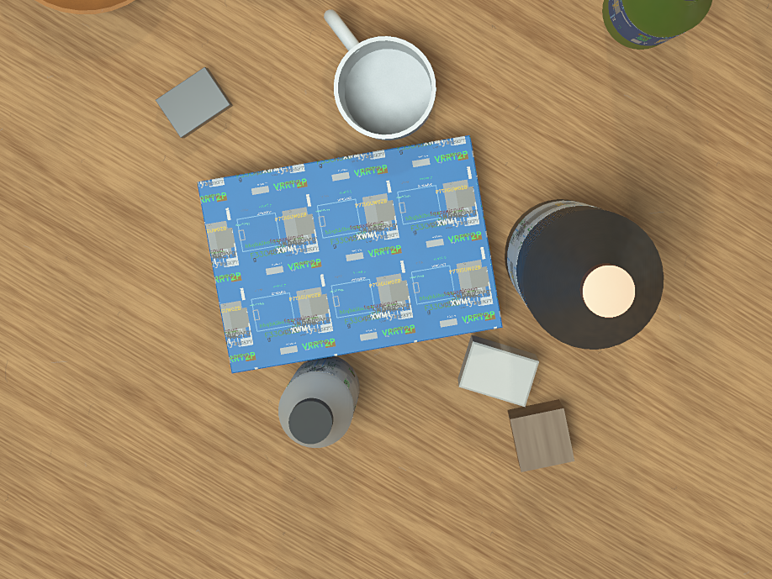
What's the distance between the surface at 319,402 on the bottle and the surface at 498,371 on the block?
16.3 centimeters.
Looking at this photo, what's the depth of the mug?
113.8 centimeters.
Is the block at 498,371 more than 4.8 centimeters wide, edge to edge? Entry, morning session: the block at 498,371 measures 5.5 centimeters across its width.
Yes.
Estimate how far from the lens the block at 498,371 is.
111.5 centimeters.
